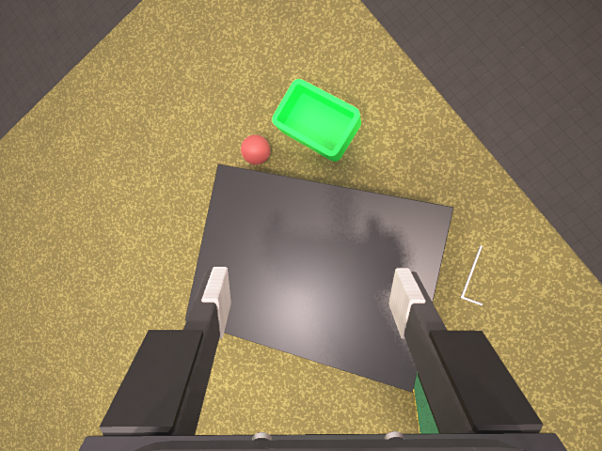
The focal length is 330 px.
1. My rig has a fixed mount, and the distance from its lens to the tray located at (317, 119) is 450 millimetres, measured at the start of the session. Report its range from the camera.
450 millimetres
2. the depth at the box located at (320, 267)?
approximately 347 millimetres
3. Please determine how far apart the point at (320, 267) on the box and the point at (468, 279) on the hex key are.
approximately 190 millimetres
